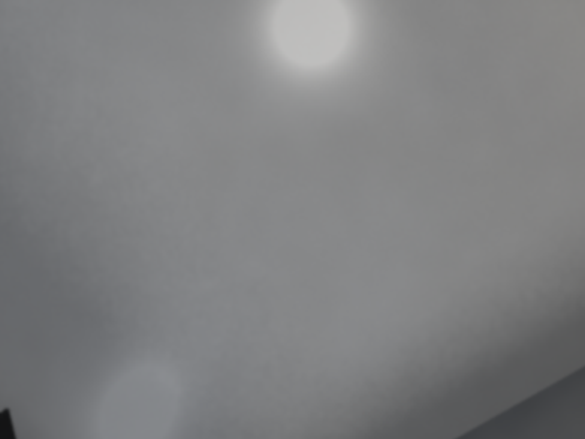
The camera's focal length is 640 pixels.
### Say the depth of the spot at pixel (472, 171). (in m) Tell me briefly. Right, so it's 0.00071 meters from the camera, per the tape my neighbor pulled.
Roughly 0.151 meters. The 0.00071 meters figure must have the wrong number or unit.

